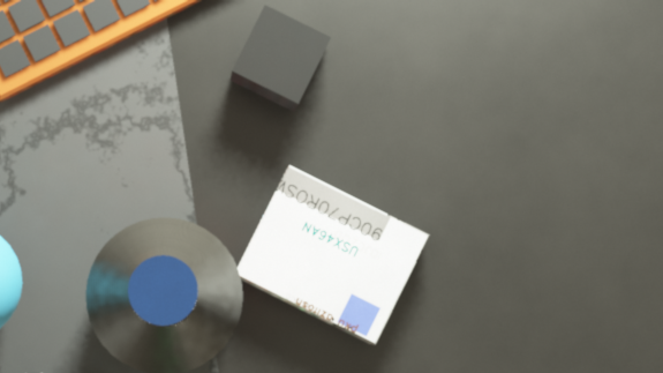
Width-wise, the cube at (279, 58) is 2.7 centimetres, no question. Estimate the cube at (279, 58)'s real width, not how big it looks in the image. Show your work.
Real span = 2.7 cm (as stated)
There's nothing to calculate: the width is 2.7 cm.
